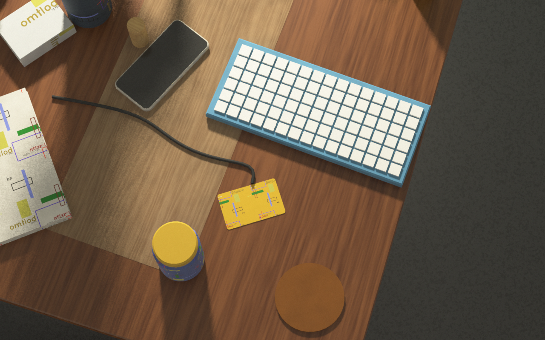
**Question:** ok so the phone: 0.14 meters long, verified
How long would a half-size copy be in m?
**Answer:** 0.07 meters

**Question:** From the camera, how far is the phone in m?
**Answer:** ~1.42 meters

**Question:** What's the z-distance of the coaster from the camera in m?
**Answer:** ~1.32 meters

